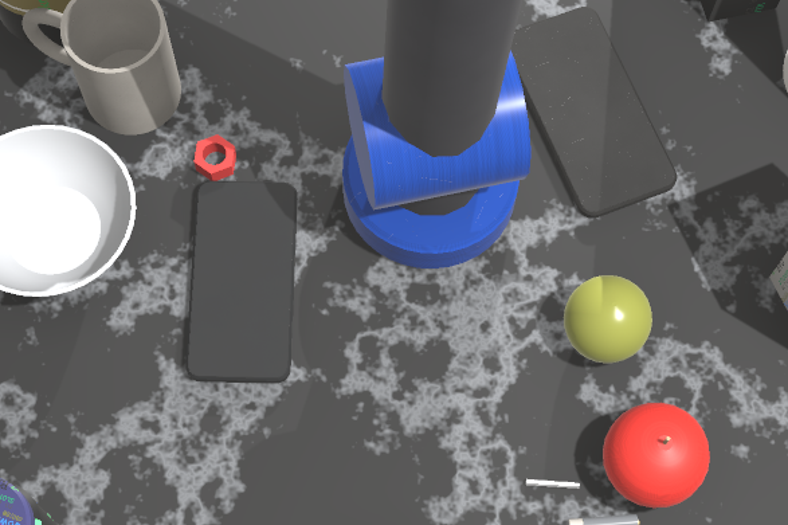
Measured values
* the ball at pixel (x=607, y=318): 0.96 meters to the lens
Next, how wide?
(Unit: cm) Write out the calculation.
Depth ~ 96.0 cm, as given
Opposite edges: (564, 318), (651, 318)
Size in the image = 651 - 564 = 87 px
Focal length ~ 1510 px
Actual size = depth * size in the image / focal length = 96.0 * 87 / 1510 = 5.5 cm
